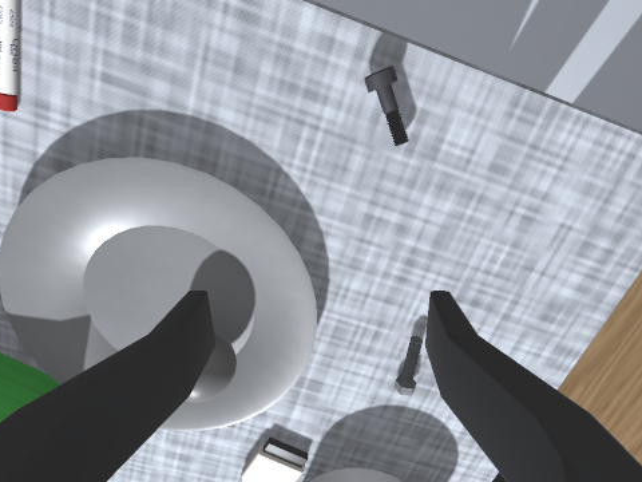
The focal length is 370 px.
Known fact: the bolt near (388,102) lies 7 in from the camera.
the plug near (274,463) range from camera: 11 in.
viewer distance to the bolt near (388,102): 7 in.
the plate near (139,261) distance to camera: 9 in.
